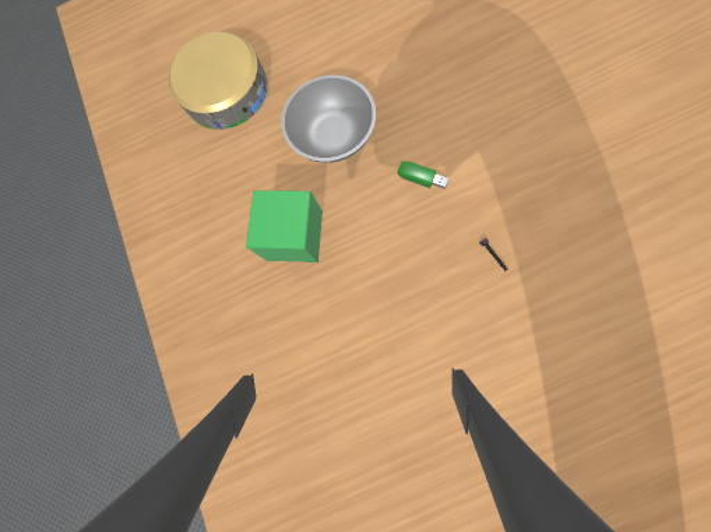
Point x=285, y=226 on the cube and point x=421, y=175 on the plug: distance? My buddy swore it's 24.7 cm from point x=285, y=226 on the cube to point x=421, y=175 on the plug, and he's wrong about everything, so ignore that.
12.3 cm.
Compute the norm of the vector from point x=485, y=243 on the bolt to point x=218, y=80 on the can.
27.2 cm.
